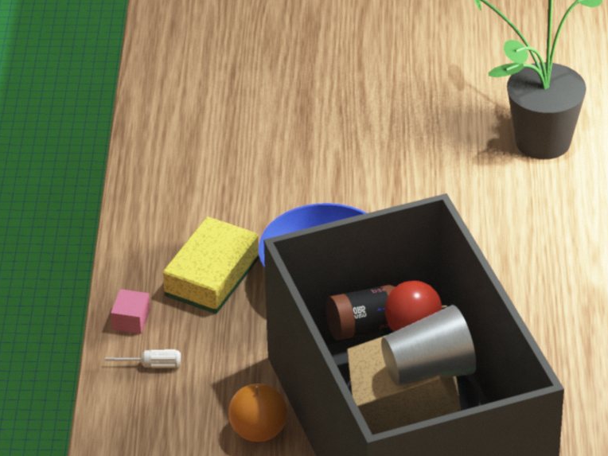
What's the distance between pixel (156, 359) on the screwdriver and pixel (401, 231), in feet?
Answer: 1
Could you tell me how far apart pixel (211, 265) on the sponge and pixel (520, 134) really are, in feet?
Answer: 1.3
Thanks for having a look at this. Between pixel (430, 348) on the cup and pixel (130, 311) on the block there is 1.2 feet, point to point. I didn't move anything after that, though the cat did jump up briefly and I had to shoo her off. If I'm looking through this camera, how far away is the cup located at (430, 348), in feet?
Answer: 7.7
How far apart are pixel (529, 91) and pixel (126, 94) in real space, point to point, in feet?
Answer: 1.5
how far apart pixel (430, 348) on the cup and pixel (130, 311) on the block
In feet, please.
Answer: 1.2
